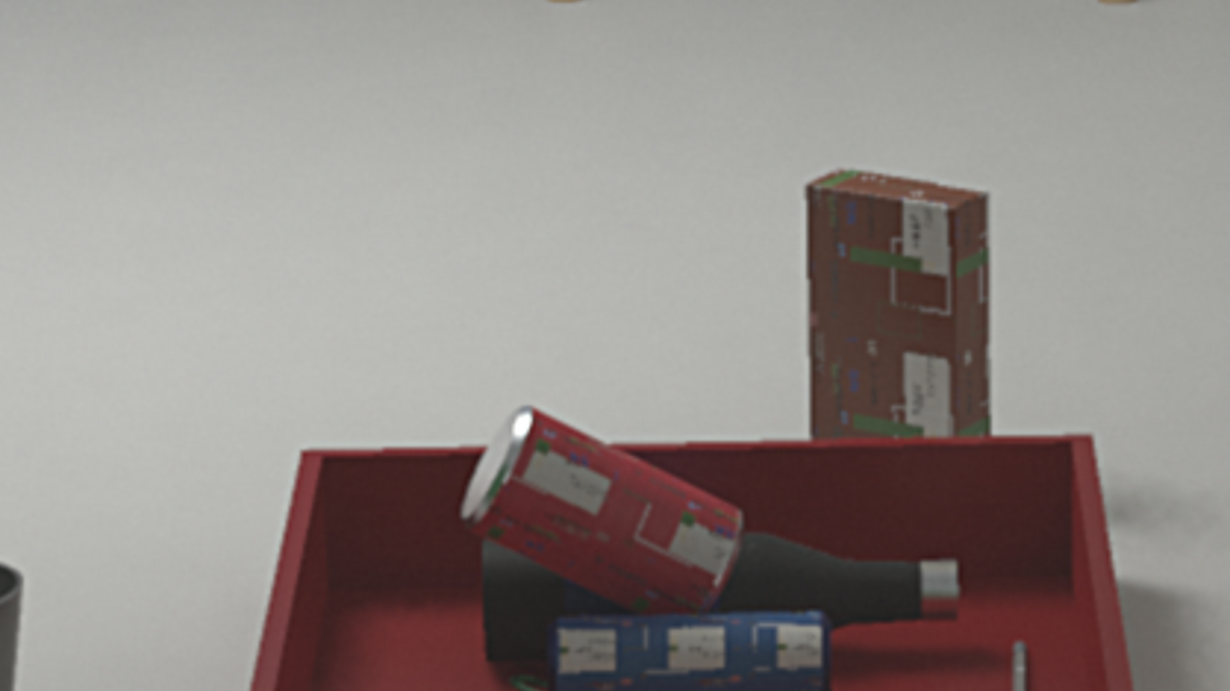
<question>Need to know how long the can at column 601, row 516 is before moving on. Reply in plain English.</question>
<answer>I make the can at column 601, row 516 about 0.4 feet.</answer>
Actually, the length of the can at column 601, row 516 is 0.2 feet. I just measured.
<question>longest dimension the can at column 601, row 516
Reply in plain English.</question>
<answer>No need to estimate: it's 0.2 feet.</answer>
